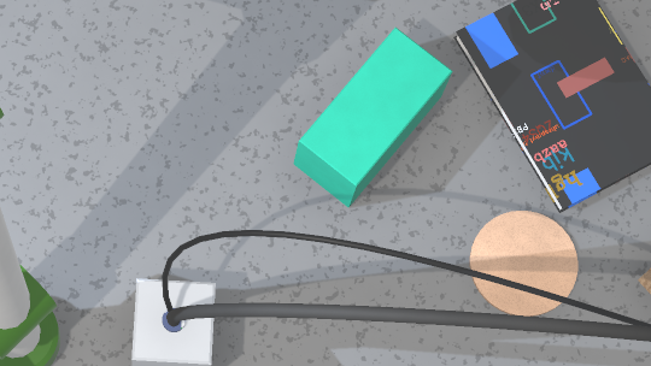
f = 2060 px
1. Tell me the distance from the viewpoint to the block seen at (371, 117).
1.64 m
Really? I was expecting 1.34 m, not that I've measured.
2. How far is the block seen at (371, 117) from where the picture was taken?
1.64 m
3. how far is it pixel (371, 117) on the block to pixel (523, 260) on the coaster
0.18 m
